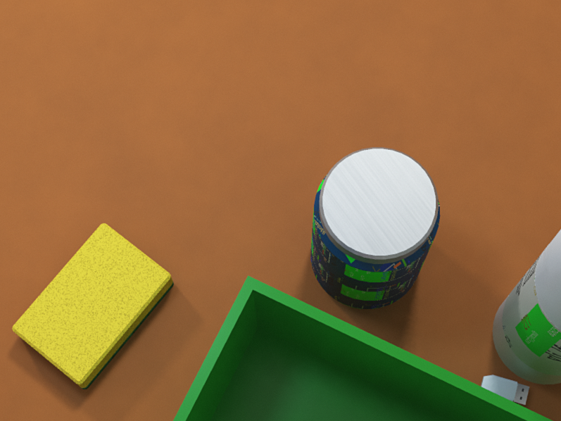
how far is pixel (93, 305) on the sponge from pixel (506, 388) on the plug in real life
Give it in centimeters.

Around 31 centimeters.

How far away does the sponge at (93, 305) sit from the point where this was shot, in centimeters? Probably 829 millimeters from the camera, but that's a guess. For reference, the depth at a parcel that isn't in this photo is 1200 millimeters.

Approximately 82 centimeters.

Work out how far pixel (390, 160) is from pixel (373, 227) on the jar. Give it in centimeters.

The distance is about 4.8 centimeters.

